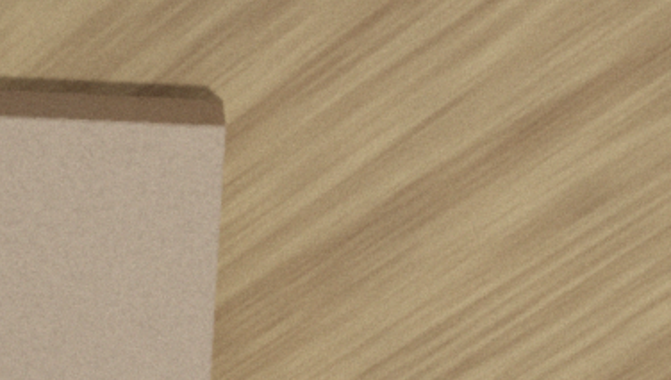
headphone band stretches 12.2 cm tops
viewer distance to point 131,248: 33 cm
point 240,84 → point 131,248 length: 7.5 cm
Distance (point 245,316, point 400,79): 12 cm
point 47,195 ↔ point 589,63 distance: 21.1 cm
